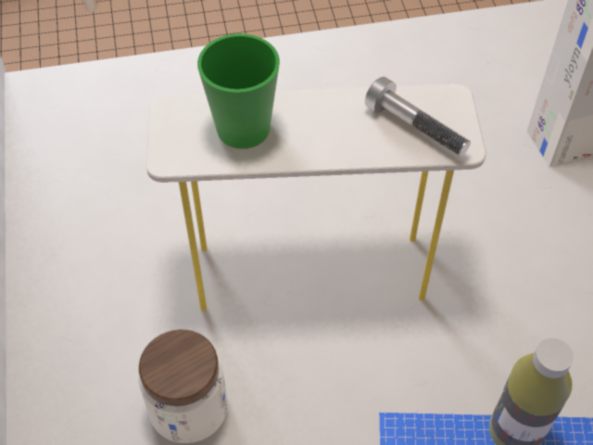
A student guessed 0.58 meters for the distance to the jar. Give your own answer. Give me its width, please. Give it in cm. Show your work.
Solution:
Distance from the camera ~ 79.6 cm
Edges: (144, 399), (222, 373)
Apparent size = sqrt((222 - 144)**2 + (399 - 373)**2) = 82 px
Focal length ~ 890 px
Actual size = distance from the camera * apparent size / focal length = 79.6 * 82 / 890 = 7.3 cm
